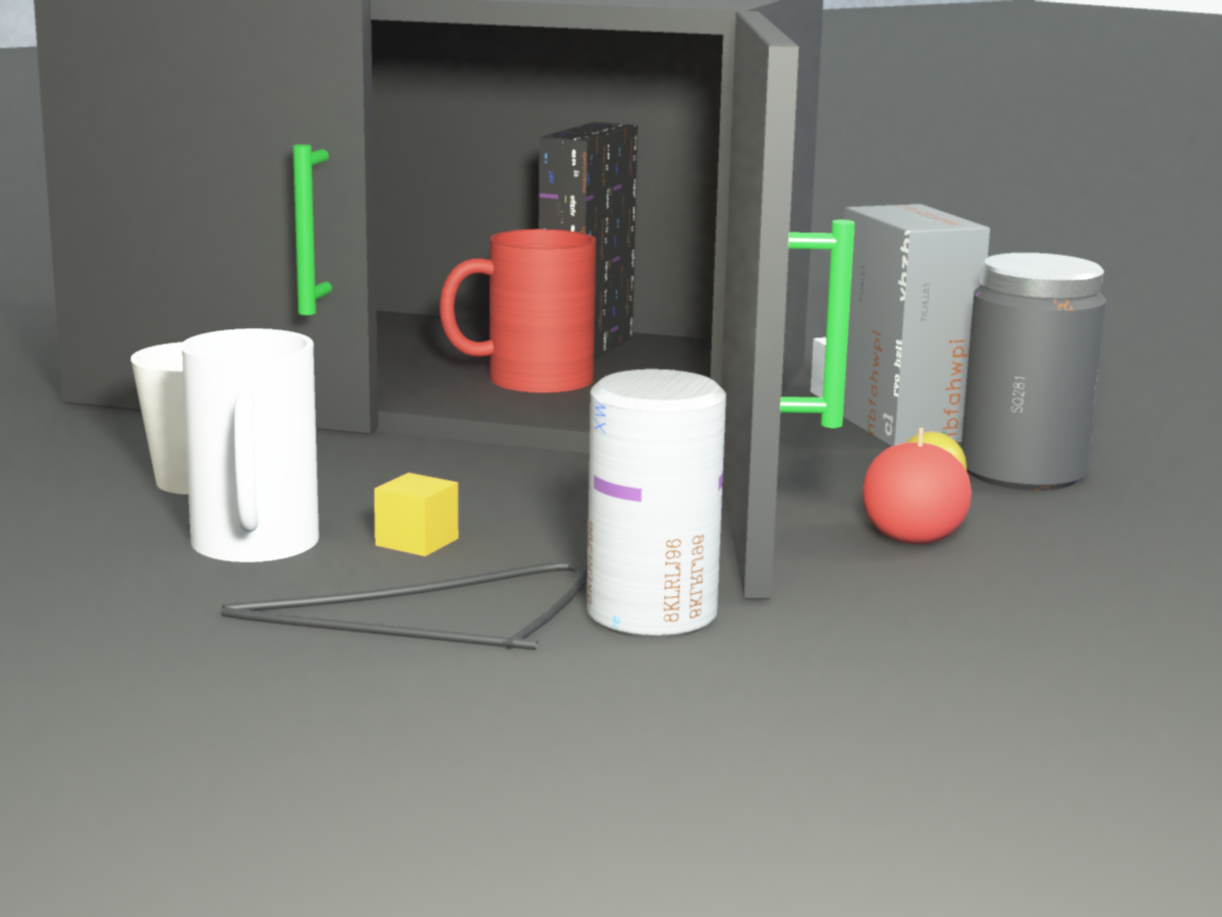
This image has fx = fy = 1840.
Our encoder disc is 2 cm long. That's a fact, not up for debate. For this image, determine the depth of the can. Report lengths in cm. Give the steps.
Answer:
Actual span ≈ 13.2 cm
Endpoints: (649, 638), (659, 370)
Span in pixels = √((659 - 649)² + (638 - 370)²) = 268 px
Depth = focal length × actual span / span in pixels = 1840 × 13.2 / 268 = 90.6 cm
